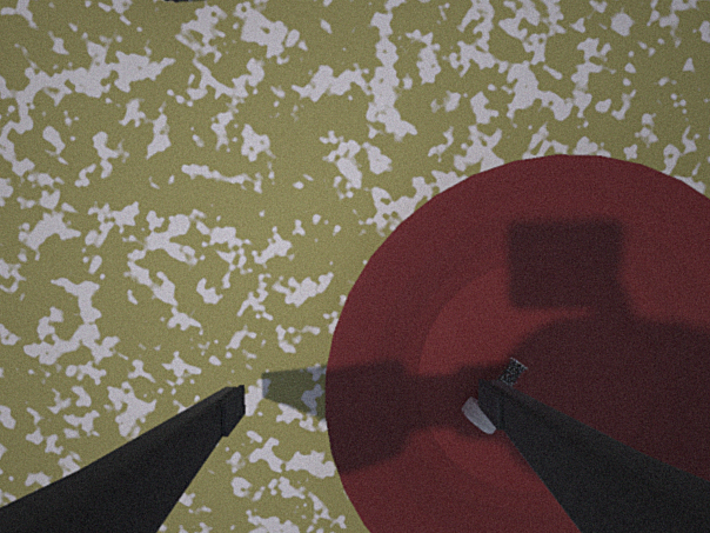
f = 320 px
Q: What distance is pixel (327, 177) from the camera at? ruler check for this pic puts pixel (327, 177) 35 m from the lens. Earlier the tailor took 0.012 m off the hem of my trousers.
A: I think there's been a mix-up: it looks like 0.146 m, not 35 m.
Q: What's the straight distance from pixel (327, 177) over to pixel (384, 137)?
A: Roughly 0.032 m.
